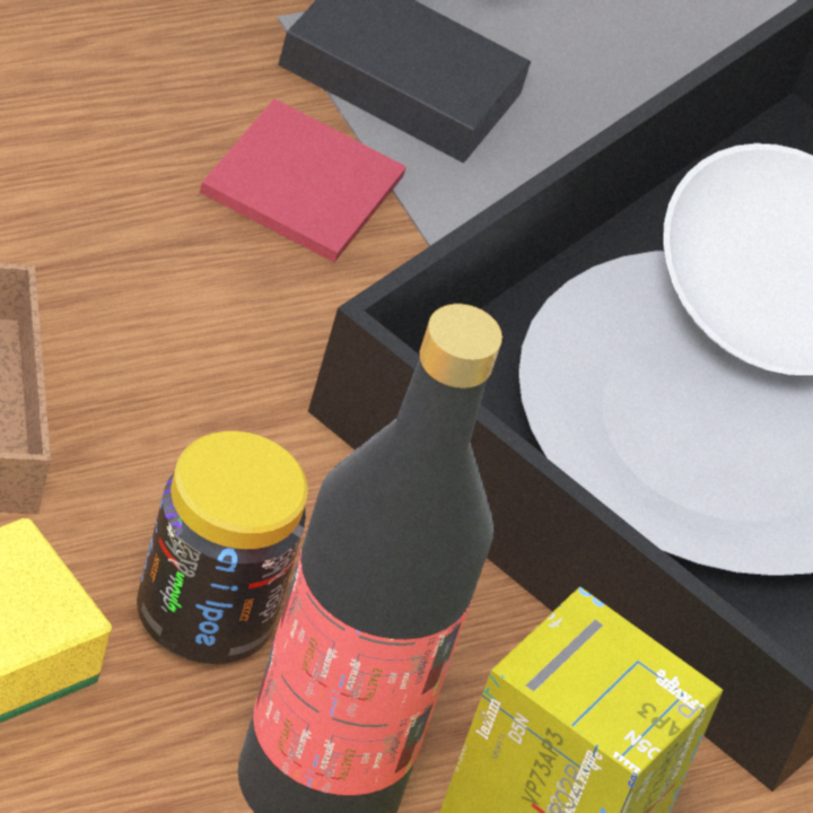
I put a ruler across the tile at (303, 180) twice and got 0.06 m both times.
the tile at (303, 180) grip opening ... 0.06 m.
